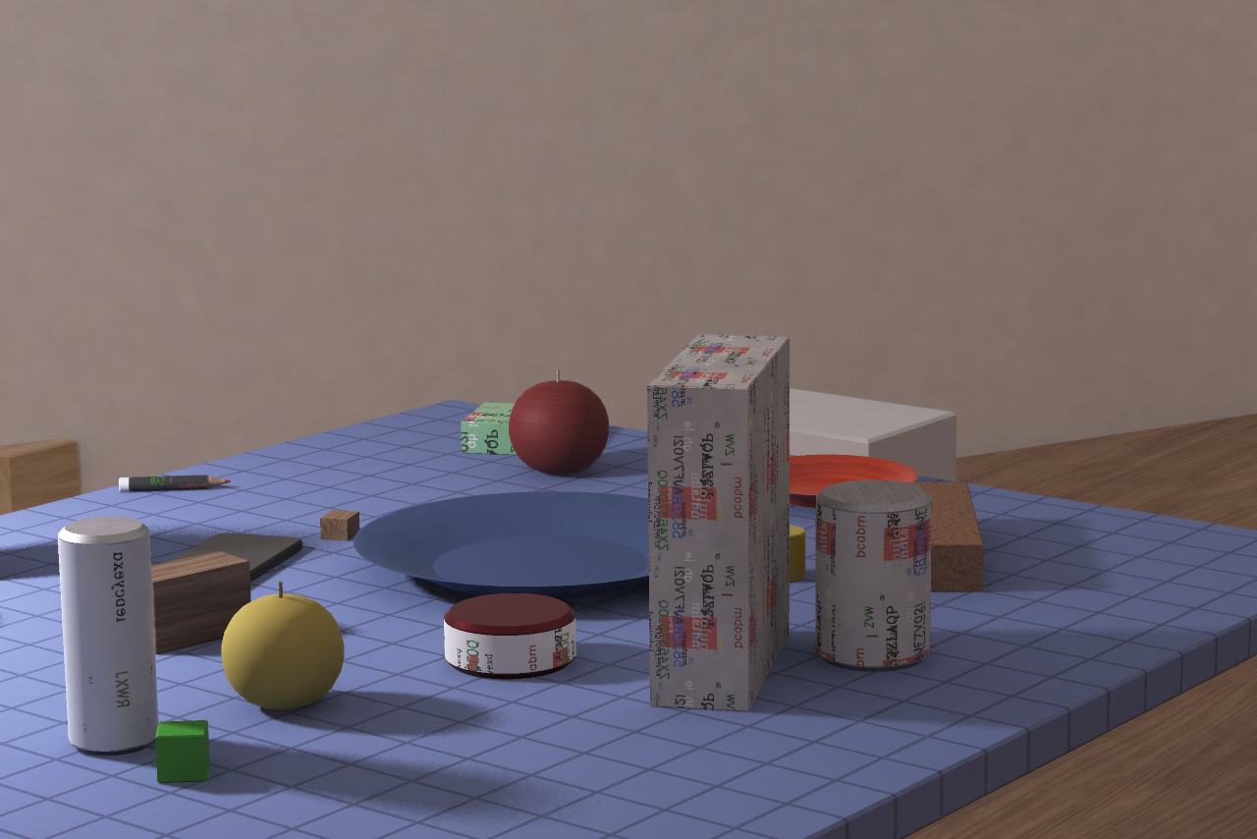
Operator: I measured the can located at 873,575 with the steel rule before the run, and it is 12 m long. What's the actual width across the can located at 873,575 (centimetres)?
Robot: 7 centimetres.
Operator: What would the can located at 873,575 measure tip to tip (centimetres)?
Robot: I think there's been a mix-up: it looks like 12 centimetres, not 12 m.
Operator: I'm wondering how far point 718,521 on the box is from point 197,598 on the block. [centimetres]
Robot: 38 centimetres.
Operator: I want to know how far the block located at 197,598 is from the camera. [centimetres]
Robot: 195 centimetres.
